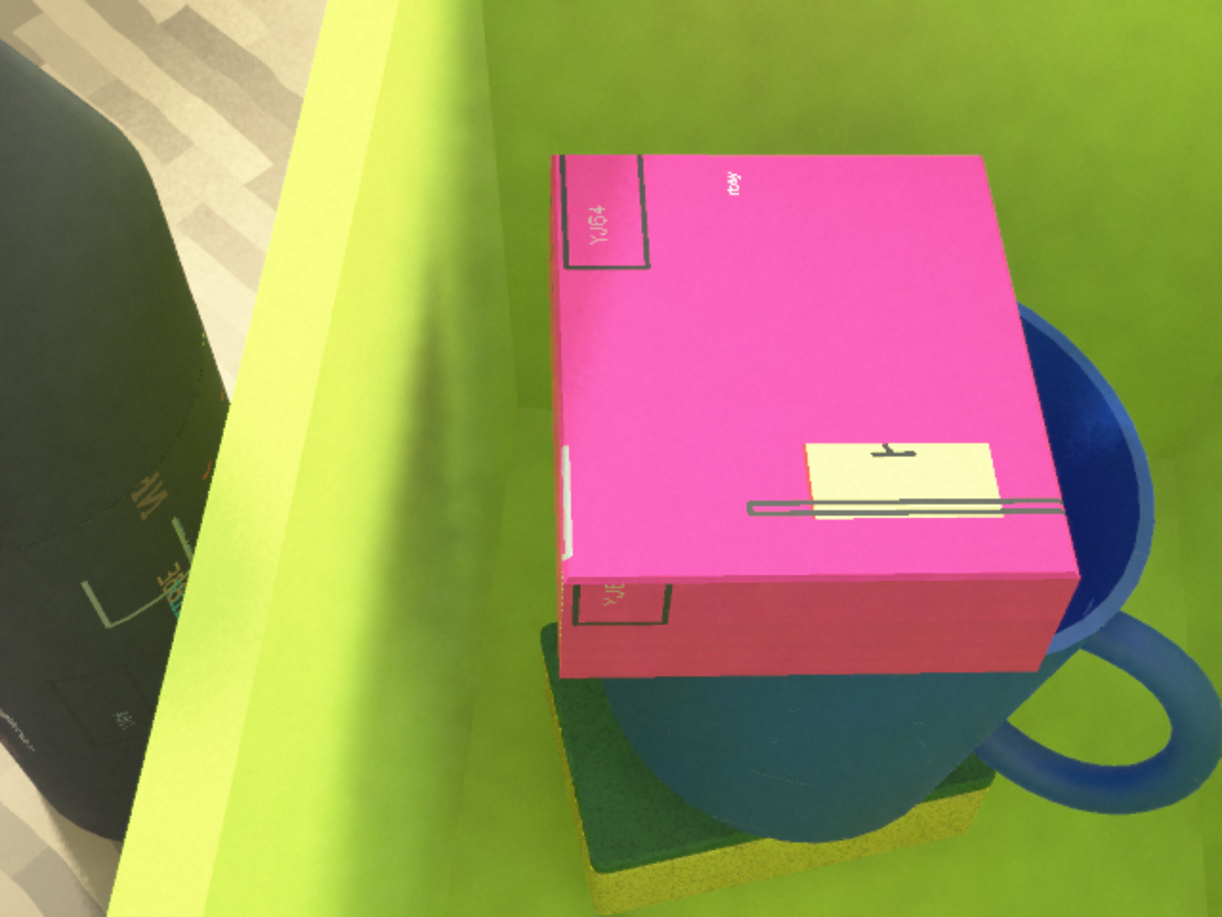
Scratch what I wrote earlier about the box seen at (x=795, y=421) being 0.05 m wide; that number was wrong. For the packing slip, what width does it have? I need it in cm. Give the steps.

Depth ~ 28.6 cm
Edge pixels: (552, 416), (1039, 409)
Apparent span = sqrt((1039 - 552)**2 + (416 - 409)**2) = 487 px
Focal length ~ 1800 px
True span = depth * apparent span / focal length = 28.6 * 487 / 1800 = 7.7 cm
